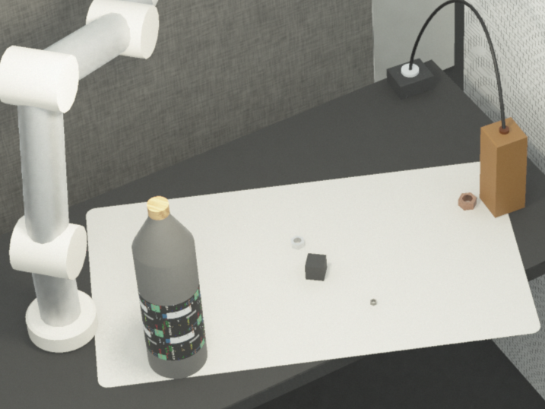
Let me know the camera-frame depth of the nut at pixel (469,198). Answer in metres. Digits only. 3.19
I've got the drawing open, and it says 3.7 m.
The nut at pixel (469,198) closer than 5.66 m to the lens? Yes.
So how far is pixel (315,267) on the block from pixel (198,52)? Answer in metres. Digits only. 0.67
